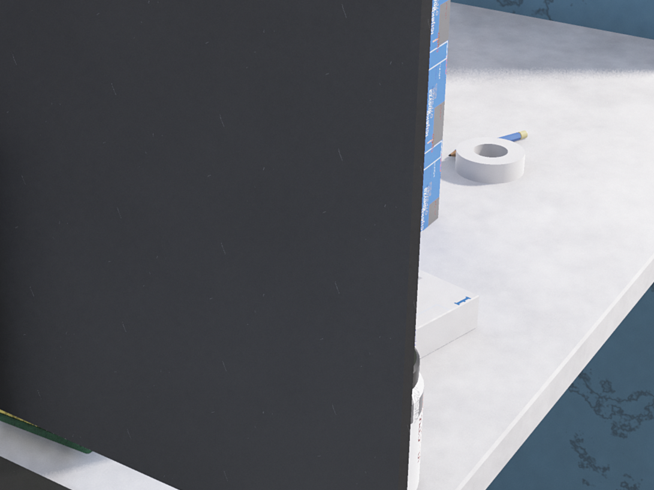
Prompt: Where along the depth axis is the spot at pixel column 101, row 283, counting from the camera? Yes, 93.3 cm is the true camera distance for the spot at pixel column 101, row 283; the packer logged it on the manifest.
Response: 93.3 cm

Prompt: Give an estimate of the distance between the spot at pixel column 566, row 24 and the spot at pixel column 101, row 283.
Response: 147.4 cm

